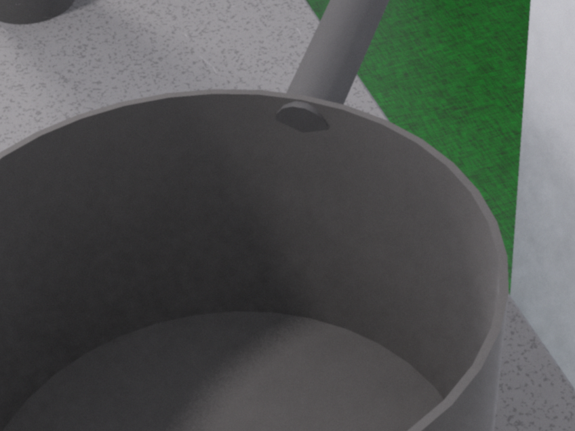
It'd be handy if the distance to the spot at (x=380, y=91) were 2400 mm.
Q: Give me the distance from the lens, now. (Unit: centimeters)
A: 214.9
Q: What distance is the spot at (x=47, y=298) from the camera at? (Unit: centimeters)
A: 57.8
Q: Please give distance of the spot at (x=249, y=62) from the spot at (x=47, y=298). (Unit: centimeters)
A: 23.8
